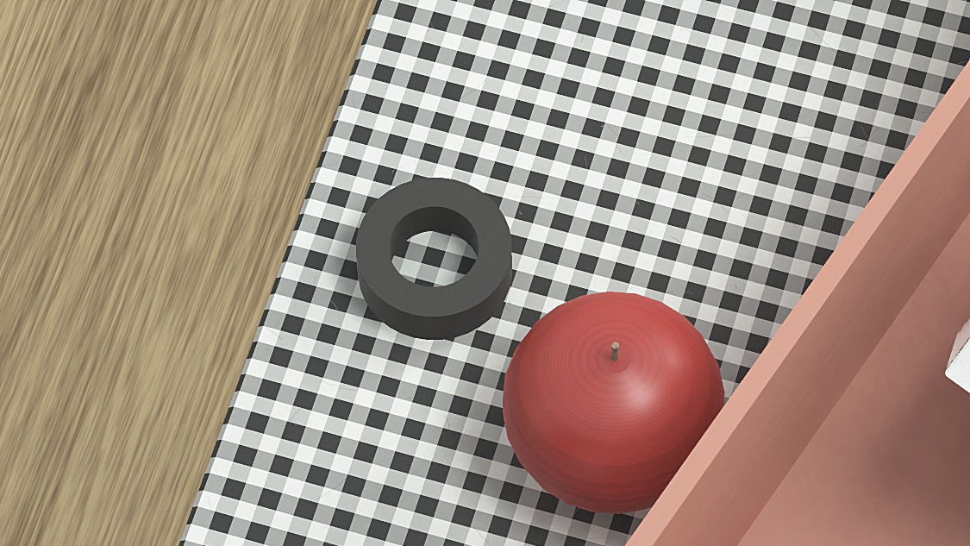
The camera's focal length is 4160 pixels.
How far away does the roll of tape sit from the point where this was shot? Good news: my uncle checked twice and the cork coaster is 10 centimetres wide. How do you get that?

Actual size ≈ 5.5 cm
Edges: (356, 258), (511, 258)
Size in pixels = 511 − 356 = 155 px
Distance from the camera = focal length × actual size / size in pixels = 4160 × 5.5 / 155 = 147.6 cm
